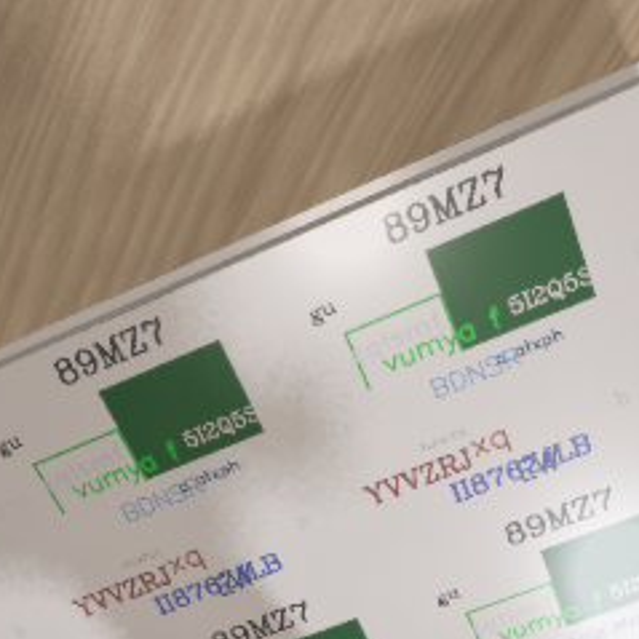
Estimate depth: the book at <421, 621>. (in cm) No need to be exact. around 16 cm
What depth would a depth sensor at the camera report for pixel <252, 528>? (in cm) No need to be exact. around 15 cm
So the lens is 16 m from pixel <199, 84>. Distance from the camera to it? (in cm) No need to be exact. It looks closer to 16 cm, so I'd double-check that 16 m.
